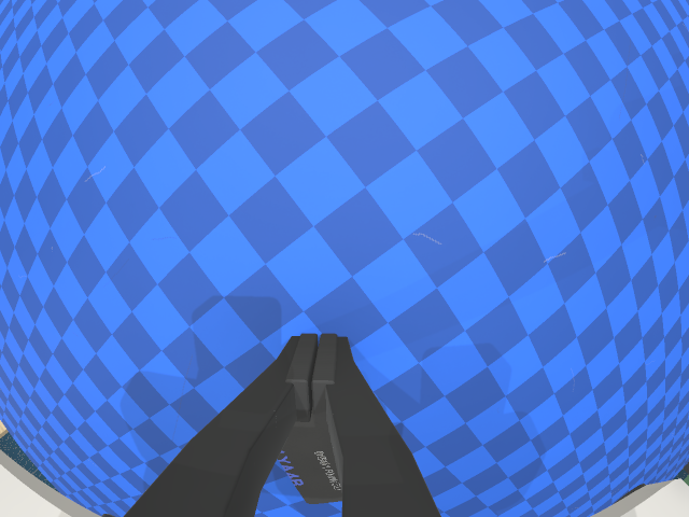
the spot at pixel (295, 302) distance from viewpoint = 4.4 in.
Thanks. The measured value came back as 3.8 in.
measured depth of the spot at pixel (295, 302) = 3.8 in.
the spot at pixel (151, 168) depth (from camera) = 3.5 in.
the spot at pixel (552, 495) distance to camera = 4.7 in.
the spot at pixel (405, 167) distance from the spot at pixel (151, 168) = 3.4 in.
